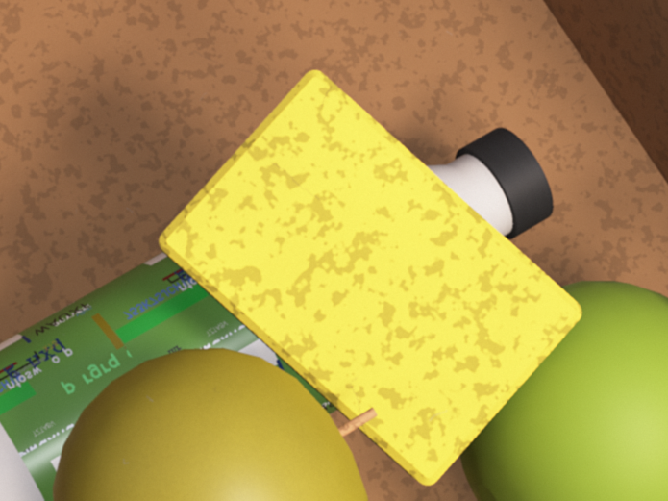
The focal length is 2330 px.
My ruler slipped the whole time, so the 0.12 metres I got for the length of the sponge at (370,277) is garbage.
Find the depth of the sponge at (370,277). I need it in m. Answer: Its depth is about 0.59 metres.
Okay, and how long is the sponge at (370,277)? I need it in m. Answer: Somewhere around 0.093 metres.
